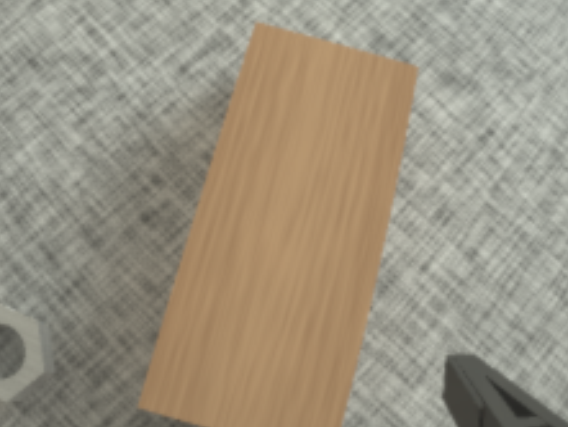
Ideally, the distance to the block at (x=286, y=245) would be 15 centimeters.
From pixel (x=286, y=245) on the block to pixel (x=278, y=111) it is 3.8 centimeters.
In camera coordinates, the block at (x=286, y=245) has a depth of 17.4 centimeters.
